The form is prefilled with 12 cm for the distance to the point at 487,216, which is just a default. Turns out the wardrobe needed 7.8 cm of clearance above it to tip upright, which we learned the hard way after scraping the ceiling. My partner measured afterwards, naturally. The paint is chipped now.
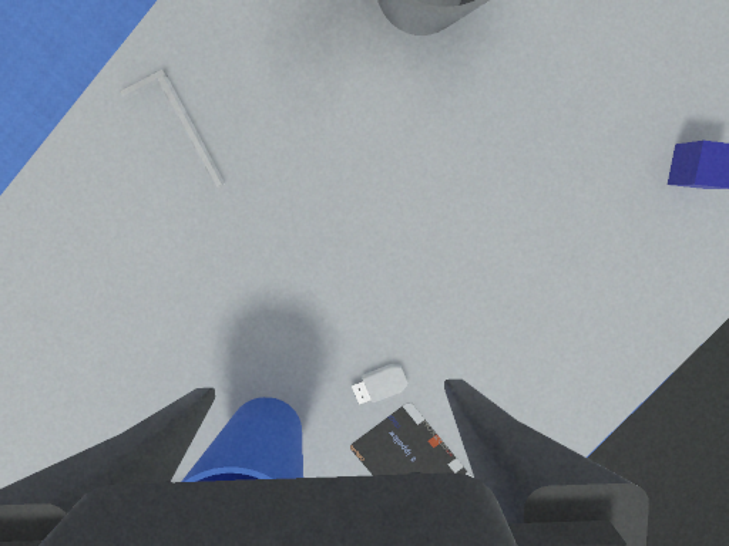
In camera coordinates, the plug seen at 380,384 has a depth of 33.4 cm.
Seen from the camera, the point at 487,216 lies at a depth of 32.5 cm.
